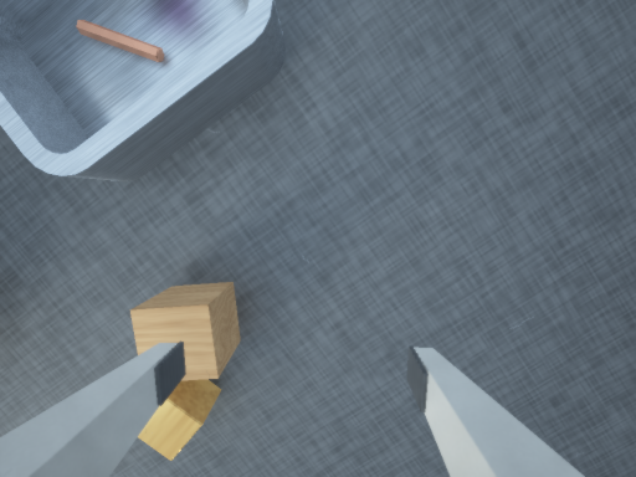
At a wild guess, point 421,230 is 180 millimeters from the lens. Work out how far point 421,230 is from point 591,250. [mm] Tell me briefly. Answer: roughly 78 millimeters
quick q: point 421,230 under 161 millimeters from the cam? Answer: Yes.
